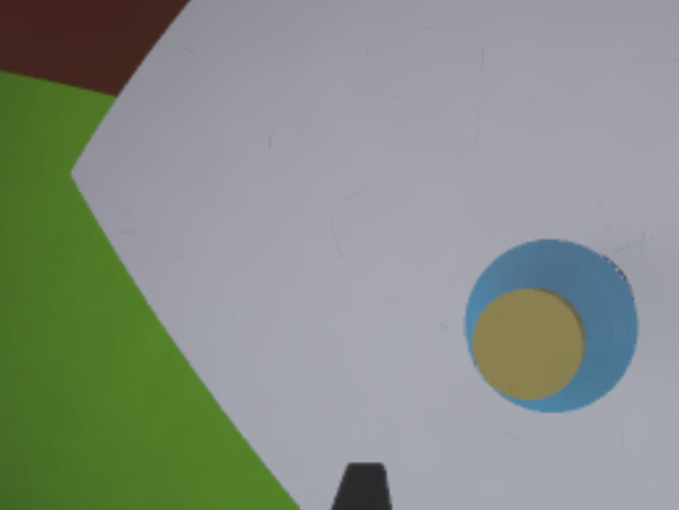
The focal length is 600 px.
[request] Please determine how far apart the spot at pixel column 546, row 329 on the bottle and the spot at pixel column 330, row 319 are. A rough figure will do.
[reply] 22 cm.
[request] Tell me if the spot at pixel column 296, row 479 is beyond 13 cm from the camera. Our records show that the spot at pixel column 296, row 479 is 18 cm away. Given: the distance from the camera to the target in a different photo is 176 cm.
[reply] Yes.
